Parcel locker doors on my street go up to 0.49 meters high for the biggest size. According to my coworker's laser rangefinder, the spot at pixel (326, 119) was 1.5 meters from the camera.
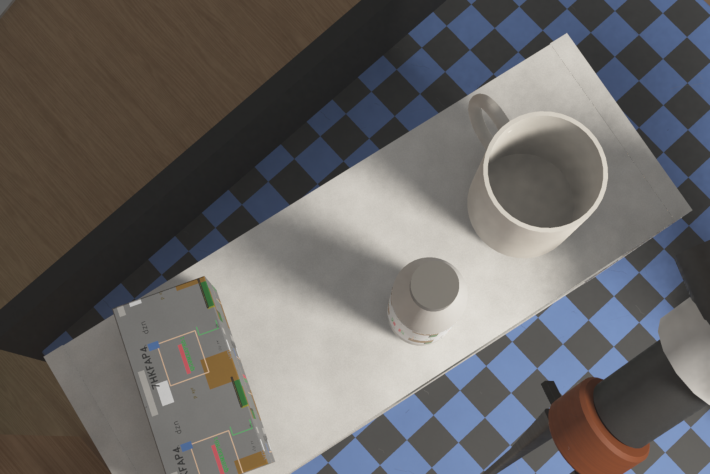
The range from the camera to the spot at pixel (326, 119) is 1.5 meters.
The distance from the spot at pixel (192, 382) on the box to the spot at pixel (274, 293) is 0.139 meters.
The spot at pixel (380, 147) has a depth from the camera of 1.493 meters.
